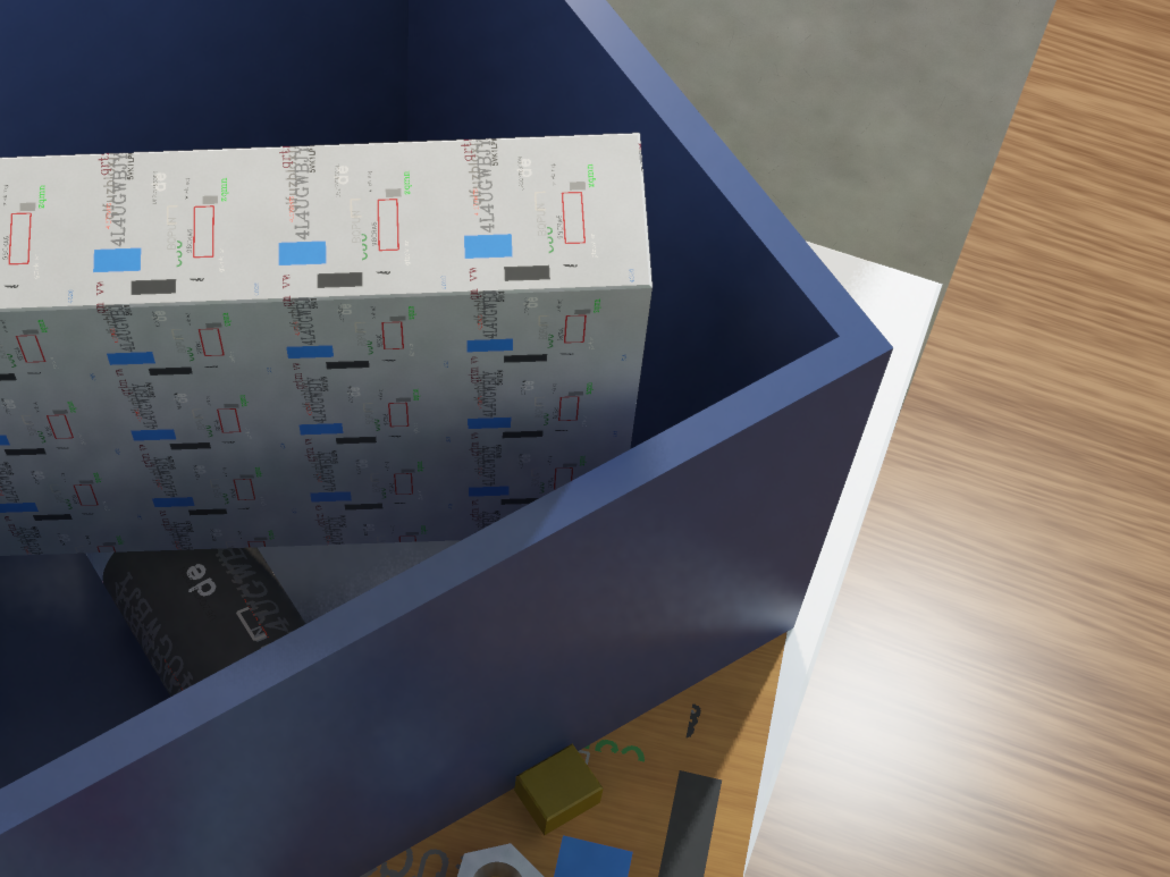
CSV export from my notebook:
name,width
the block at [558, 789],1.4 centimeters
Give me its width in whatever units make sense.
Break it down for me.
Physical size ≈ 1.4 cm (from the question)
No estimate is needed, so the answer is 1.4 cm.
